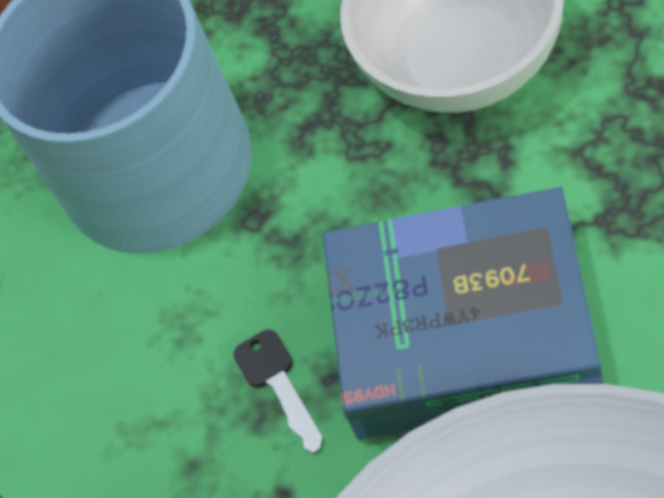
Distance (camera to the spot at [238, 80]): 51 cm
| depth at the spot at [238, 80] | 51 cm |
